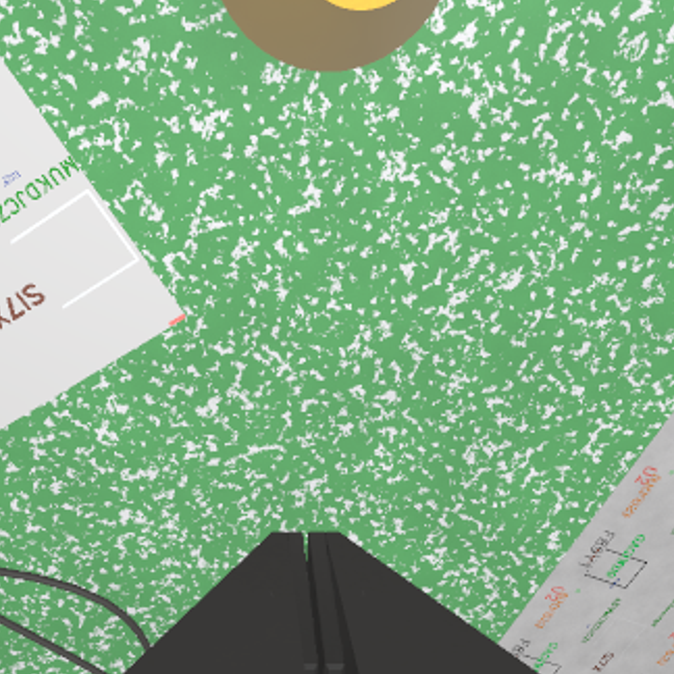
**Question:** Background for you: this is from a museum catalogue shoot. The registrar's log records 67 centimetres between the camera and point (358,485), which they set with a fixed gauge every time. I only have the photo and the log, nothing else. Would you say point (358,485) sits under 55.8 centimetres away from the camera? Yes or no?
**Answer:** no

